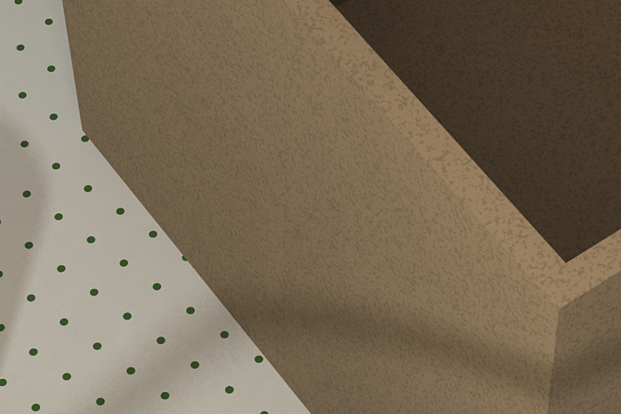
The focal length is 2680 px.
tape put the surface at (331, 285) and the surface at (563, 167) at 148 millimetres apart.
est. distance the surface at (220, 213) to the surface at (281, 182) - 66 millimetres
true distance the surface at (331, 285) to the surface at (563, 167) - 148 millimetres
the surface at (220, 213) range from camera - 772 millimetres
